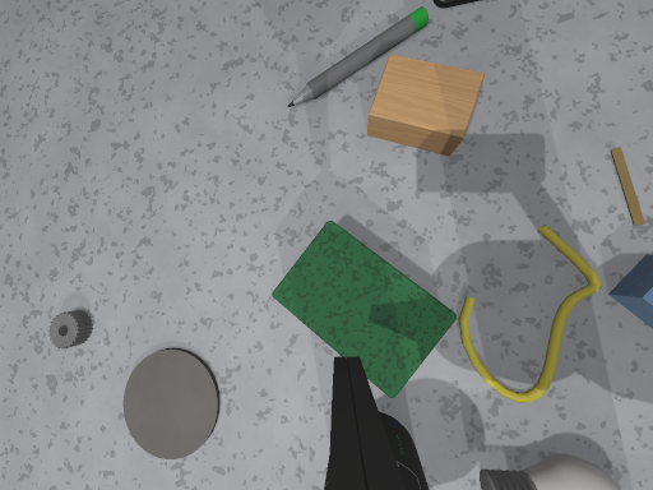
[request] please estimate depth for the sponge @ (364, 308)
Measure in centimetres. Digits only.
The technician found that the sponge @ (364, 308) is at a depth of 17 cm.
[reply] 17
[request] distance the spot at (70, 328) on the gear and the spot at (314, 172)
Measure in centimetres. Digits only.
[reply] 26.5
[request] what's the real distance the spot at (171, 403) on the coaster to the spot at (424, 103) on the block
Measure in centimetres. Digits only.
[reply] 32.1
